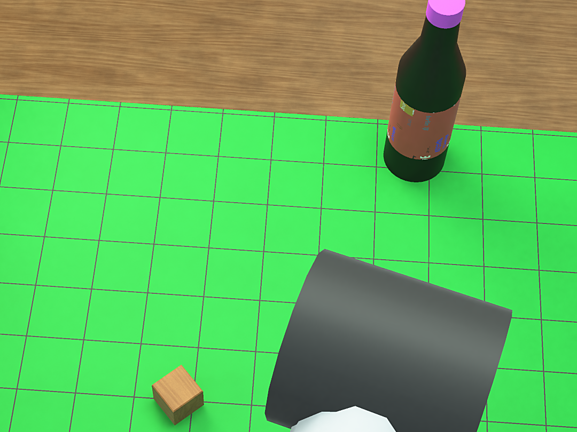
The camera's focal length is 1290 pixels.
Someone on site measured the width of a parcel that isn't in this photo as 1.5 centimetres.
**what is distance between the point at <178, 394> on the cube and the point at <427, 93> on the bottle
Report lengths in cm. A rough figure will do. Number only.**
34

